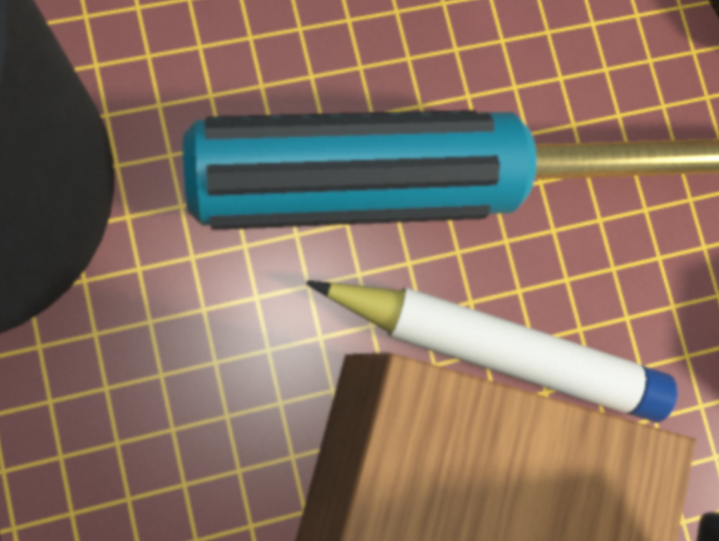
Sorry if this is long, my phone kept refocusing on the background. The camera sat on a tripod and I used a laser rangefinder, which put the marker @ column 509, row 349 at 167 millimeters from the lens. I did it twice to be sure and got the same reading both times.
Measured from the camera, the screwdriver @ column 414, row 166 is 155 millimeters away.
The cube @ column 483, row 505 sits 119 millimeters from the camera.
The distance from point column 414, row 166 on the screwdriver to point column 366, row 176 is 10 millimeters.
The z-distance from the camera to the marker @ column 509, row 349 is 167 millimeters.
